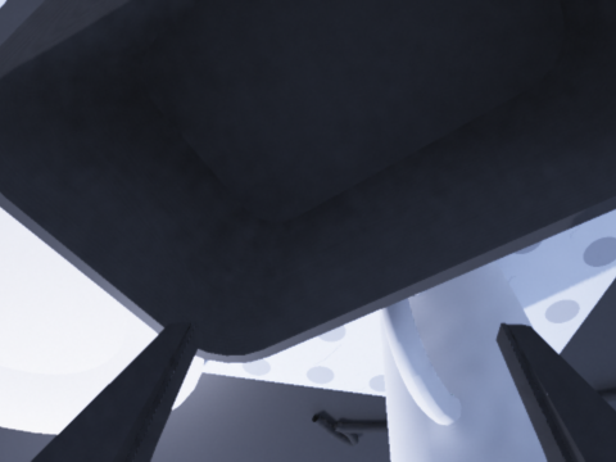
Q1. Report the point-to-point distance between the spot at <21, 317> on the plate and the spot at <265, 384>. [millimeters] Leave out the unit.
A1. 153

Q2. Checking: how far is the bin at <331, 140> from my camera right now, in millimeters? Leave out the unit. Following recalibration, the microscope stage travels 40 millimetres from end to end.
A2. 161

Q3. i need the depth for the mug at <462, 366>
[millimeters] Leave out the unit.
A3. 127

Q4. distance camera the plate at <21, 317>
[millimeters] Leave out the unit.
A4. 240

